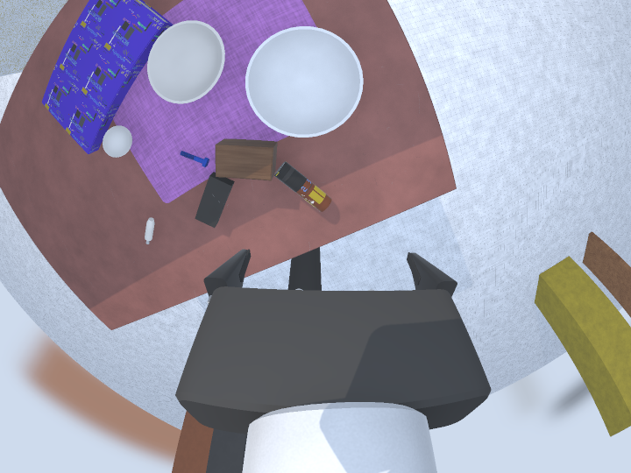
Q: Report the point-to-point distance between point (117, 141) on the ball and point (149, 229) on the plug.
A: about 13.7 cm
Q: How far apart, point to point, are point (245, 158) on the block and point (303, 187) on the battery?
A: about 7.1 cm
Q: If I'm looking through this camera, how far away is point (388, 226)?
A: about 135.8 cm
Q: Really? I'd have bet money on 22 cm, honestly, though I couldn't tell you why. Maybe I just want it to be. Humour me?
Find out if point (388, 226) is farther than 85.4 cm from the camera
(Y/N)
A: Y
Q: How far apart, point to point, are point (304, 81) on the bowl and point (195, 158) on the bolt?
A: about 15 cm
